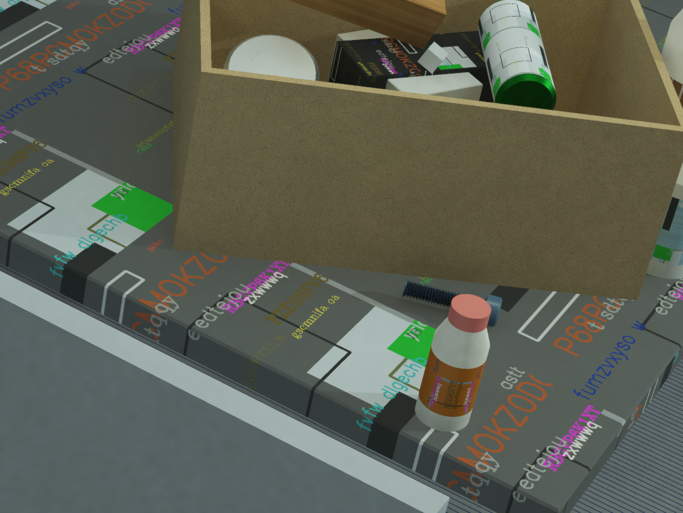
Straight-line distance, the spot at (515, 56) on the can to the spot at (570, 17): 0.19 m.
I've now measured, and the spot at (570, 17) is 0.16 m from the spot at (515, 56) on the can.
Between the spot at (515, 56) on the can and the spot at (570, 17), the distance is 0.16 m.
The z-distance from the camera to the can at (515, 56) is 1.41 m.
